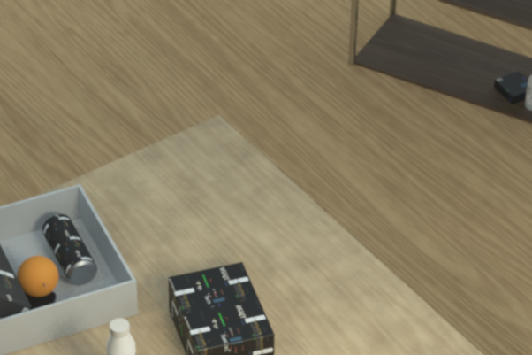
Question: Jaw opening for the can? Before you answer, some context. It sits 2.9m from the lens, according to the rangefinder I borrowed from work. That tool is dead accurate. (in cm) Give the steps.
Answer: Distance from the camera = 290.0 cm (your figure)
Endpoints: (56, 256), (83, 241)
Apparent size = sqrt((83 - 56)^2 + (256 - 241)^2) = 31 px
Focal length: about 1920 px
Physical size = distance from the camera * apparent size / focal length = 290.0 * 31 / 1920 = 4.7 cm
